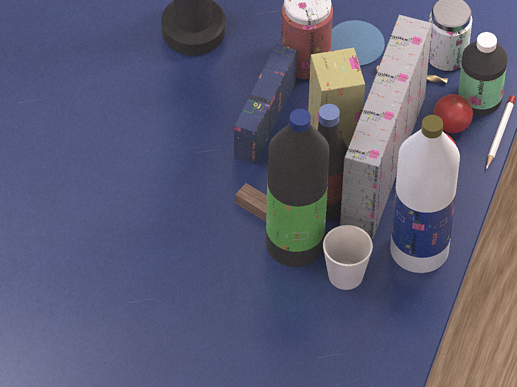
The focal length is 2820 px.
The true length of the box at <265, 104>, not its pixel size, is 0.2 m.
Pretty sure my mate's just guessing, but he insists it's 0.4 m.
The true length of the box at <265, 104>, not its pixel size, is 0.2 m.
